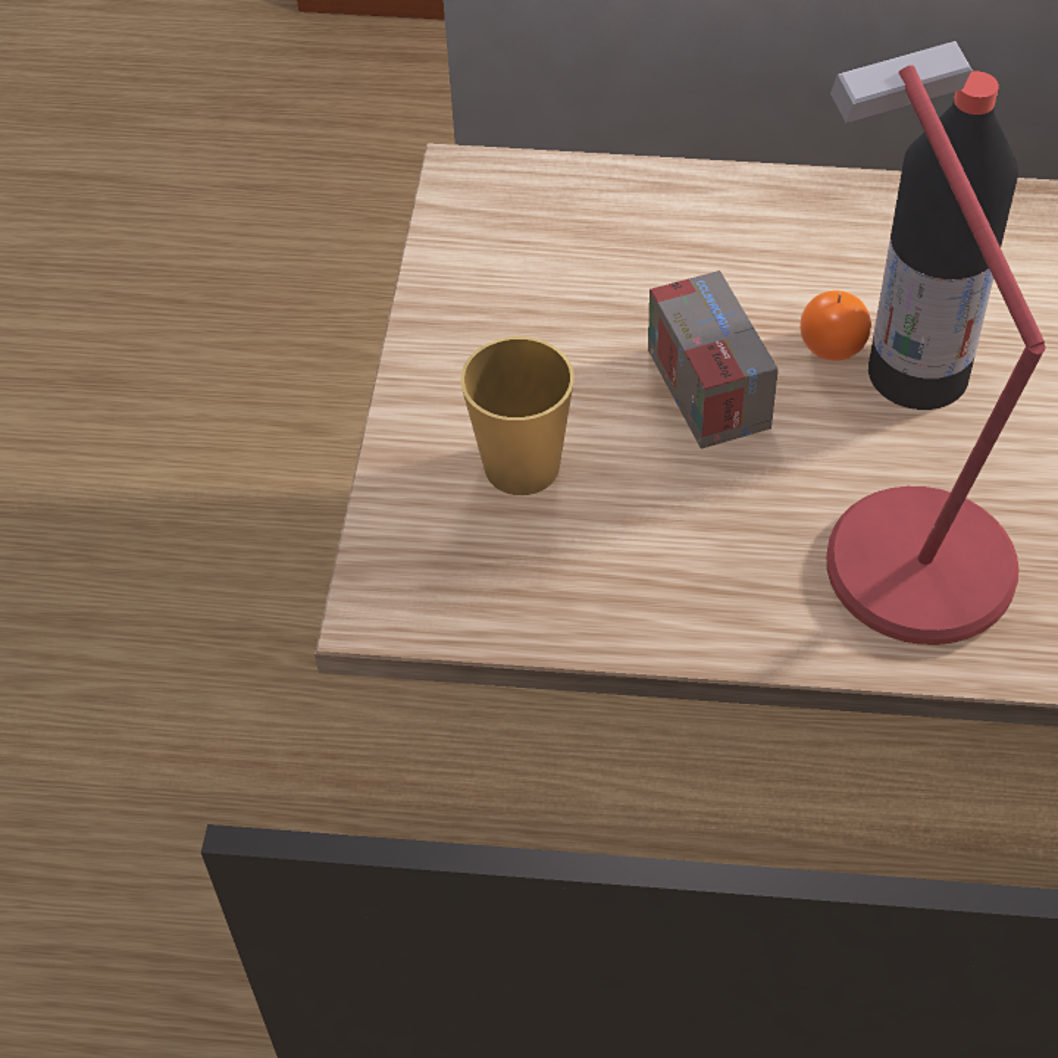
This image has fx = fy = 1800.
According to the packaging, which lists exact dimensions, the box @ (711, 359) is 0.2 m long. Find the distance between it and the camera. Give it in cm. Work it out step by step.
Physical span = 20.0 cm (from the question)
Opposite edges: (672, 284), (752, 433)
Apparent span = √((752 − 672)² + (433 − 284)²) = 169 px
Distance = focal length × physical span / apparent span = 1800 × 20.0 / 169 = 213.0 cm
